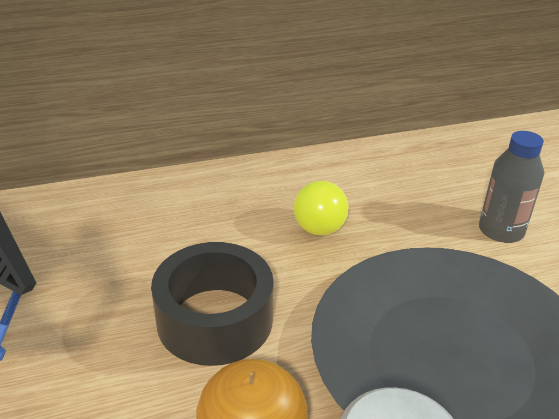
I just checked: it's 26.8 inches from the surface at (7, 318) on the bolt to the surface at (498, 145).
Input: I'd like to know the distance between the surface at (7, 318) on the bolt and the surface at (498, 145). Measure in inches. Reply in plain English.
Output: I get 26.8 inches.
